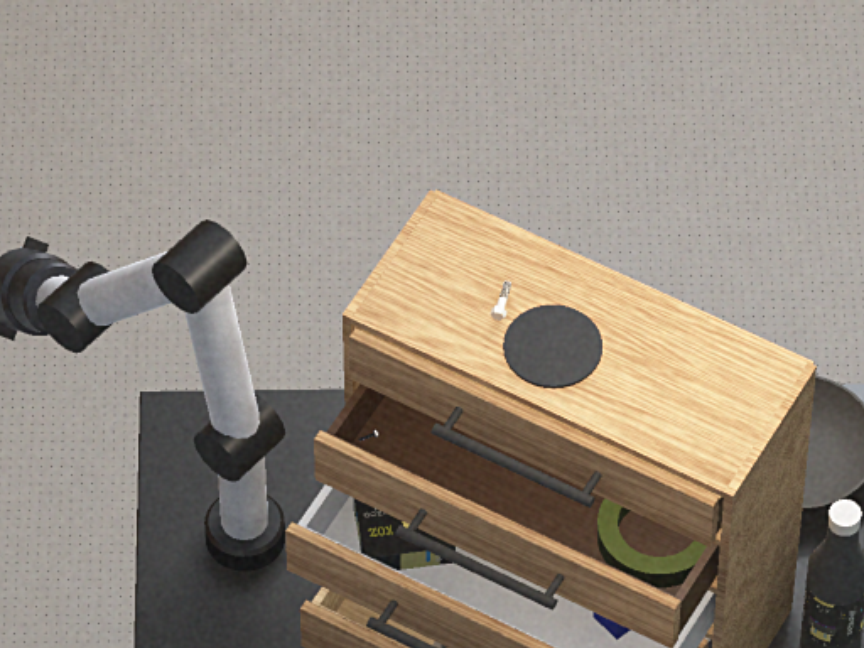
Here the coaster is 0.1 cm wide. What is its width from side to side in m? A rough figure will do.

Roughly 0.1m. The 0.1 cm figure must have the wrong number or unit.

